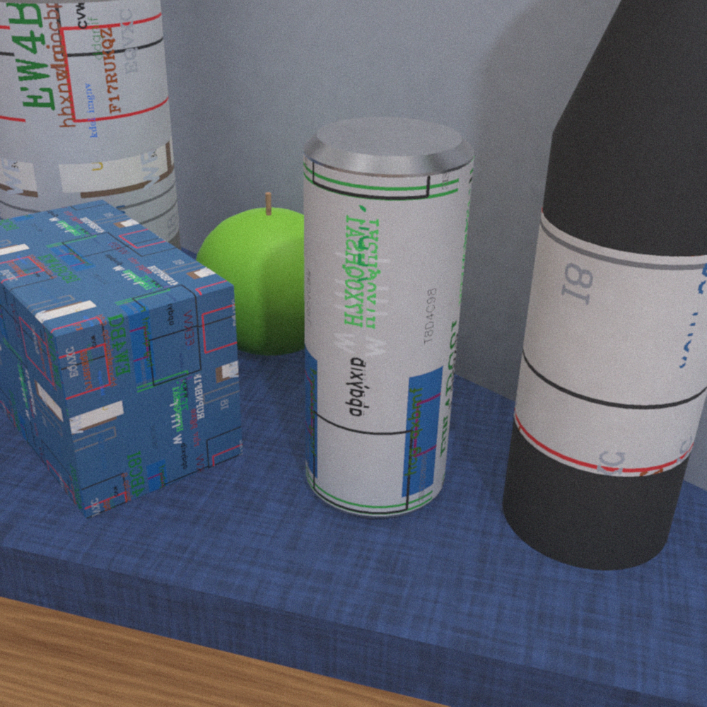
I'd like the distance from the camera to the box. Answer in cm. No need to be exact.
29 centimetres.

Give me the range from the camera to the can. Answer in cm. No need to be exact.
26 centimetres.

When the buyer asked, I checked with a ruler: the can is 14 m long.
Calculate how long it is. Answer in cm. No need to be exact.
14 m can't be right. It looks like about 14 centimetres.

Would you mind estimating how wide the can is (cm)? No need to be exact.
5 centimetres.

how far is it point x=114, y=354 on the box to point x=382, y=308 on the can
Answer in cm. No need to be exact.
9 centimetres.

